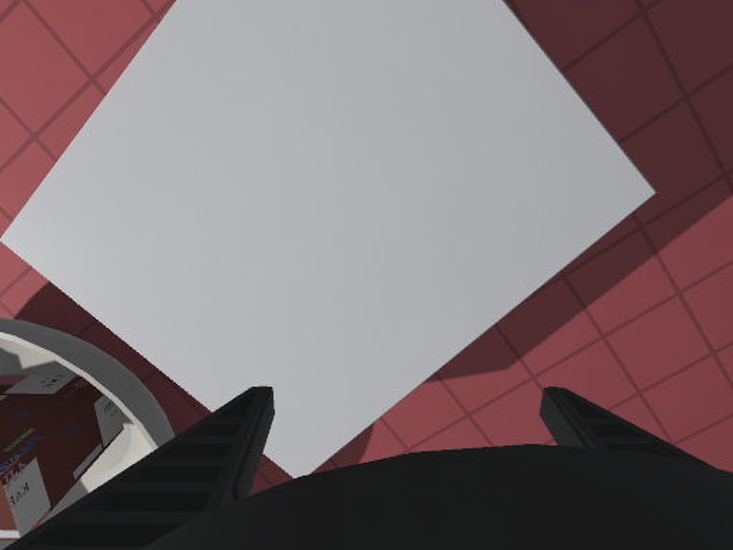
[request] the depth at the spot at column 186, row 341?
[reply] 17.9 centimeters
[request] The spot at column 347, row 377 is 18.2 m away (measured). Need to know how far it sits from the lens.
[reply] It looks closer to 18.2 centimeters, so I'd double-check that 18.2 m.
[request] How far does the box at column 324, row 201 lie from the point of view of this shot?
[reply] 15.9 centimeters
